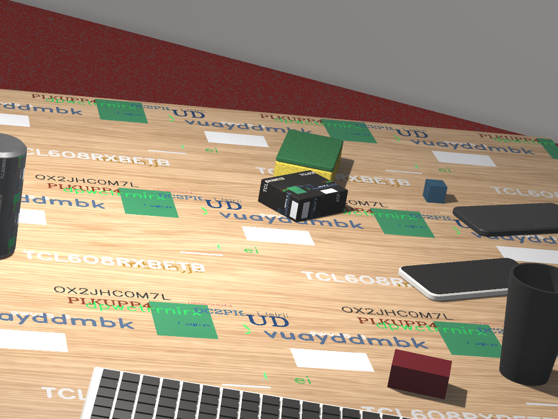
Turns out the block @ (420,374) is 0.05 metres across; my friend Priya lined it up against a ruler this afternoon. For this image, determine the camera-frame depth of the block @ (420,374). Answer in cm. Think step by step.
True size = 5.0 cm (as stated)
Edges: (391, 368), (448, 380)
Apparent size = √((448 − 391)² + (380 − 368)²) = 58 px
Focal length ≈ 1950 px
Depth = focal length × true size ÷ apparent size = 1950 × 5.0 ÷ 58 = 168.1 cm
